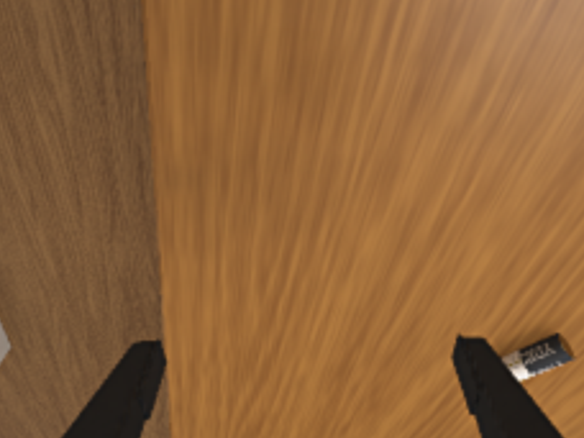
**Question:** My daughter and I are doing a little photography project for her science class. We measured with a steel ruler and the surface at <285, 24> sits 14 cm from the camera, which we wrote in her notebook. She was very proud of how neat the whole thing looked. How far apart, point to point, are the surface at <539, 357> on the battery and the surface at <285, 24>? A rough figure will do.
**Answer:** 20 cm

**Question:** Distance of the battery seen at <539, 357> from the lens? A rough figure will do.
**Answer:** 22 cm.

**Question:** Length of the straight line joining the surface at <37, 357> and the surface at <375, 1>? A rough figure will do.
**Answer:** Straight line: 164 cm.

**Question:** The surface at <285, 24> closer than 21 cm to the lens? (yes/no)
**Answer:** yes

